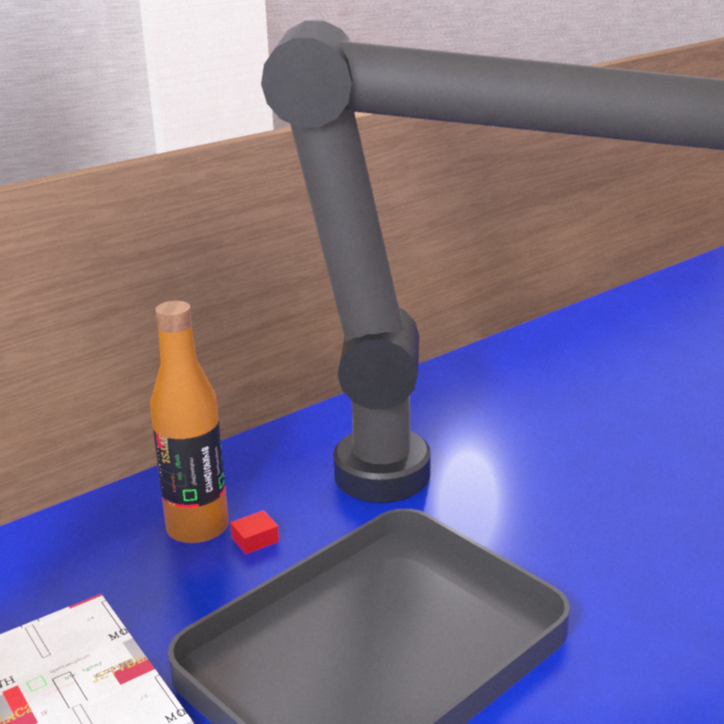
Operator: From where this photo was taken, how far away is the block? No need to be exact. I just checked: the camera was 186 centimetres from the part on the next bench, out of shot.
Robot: Around 100 centimetres
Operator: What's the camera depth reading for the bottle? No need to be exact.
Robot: Around 97 centimetres
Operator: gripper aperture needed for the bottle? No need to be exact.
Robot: Around 6 centimetres
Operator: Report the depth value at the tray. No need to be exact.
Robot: Around 90 centimetres
